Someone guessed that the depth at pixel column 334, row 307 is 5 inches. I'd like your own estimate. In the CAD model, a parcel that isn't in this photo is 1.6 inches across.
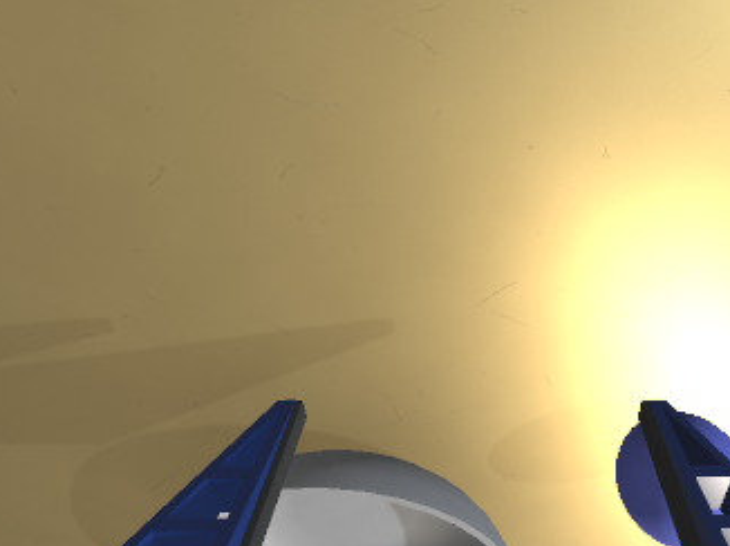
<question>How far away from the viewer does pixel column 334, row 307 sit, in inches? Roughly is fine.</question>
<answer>About 7 inches</answer>
